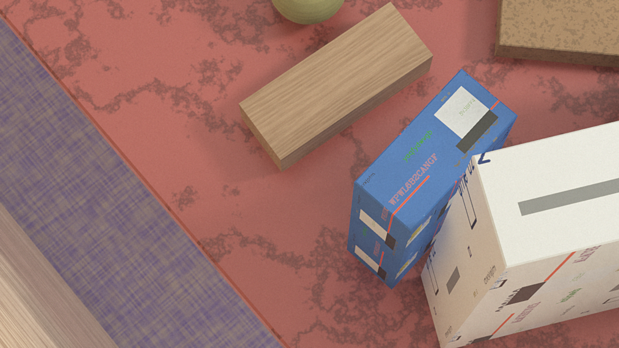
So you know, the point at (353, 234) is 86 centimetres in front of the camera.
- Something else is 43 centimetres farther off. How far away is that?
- 129 centimetres
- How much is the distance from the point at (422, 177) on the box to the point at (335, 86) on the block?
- 20.9 centimetres
